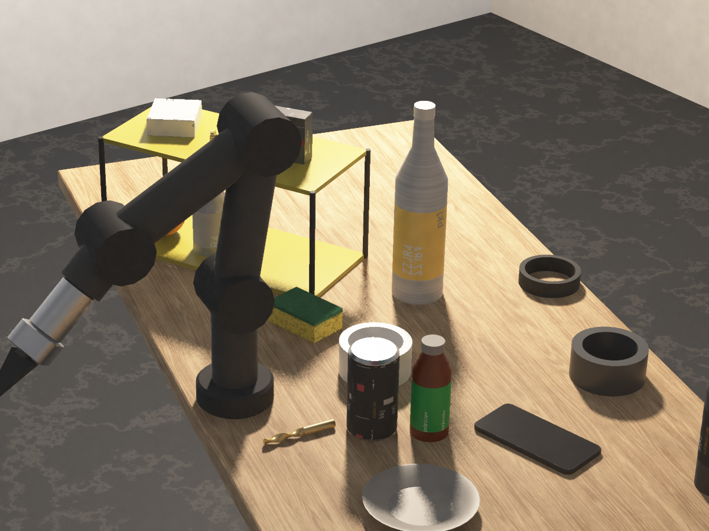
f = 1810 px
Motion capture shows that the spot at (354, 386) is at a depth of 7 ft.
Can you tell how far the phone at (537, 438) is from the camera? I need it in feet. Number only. 7
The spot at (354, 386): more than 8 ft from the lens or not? no
